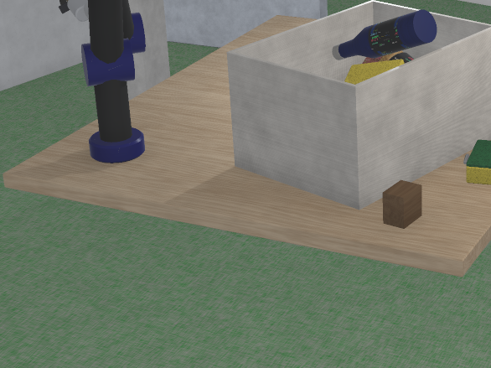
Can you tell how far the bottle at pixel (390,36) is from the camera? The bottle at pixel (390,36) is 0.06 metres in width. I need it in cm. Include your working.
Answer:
Actual span ≈ 6.0 cm (from the question)
Edges: (379, 22), (389, 53)
Span in the image = √((389 − 379)² + (53 − 22)²) = 33 px
Focal length ≈ 1210 px
Distance from the camera = focal length × actual span ÷ span in the image = 1210 × 6.0 ÷ 33 = 220.0 cm
